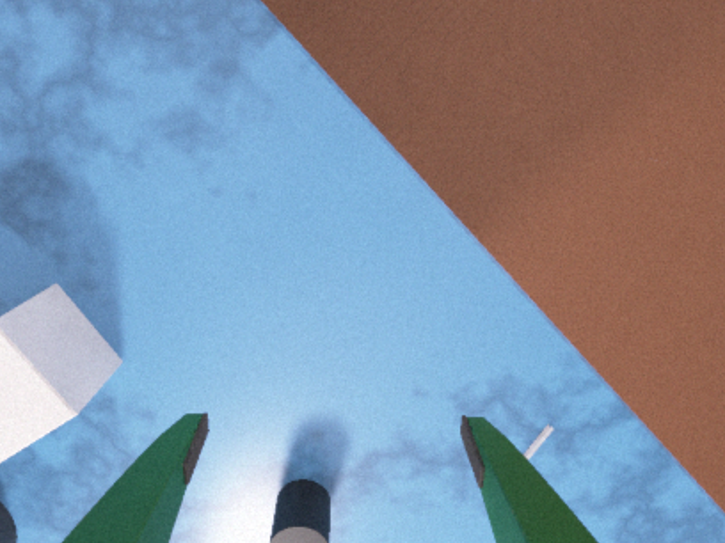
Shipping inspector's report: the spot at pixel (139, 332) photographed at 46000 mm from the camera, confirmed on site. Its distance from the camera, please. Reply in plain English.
That 46000 mm doesn't fit this picture. I'd estimate 273 mm.
